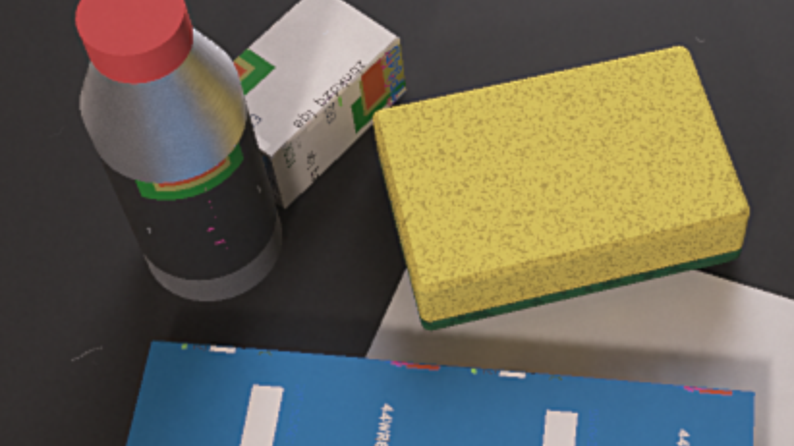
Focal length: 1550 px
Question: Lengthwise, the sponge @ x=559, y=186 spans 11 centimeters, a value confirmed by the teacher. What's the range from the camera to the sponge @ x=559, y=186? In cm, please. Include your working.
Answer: True size ≈ 11.0 cm (your figure)
Edges: (396, 222), (723, 146)
Size in the image = √((723 − 396)² + (222 − 146)²) = 336 px
Depth = focal length × true size ÷ size in the image = 1550 × 11.0 ÷ 336 = 50.7 cm
